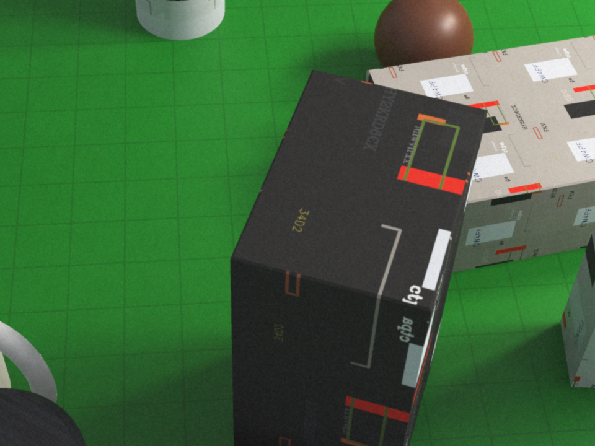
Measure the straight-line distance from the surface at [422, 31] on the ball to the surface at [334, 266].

Straight line: 29.1 cm.

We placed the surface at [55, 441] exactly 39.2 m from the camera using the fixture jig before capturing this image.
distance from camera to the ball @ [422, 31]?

The camera is 64 cm from the ball @ [422, 31].

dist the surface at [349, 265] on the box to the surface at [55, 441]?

Close to 11.5 cm.

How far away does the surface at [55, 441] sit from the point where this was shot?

It looks closer to 39.2 cm, so I'd double-check that 39.2 m.

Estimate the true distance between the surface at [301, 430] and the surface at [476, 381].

approx 13.4 cm

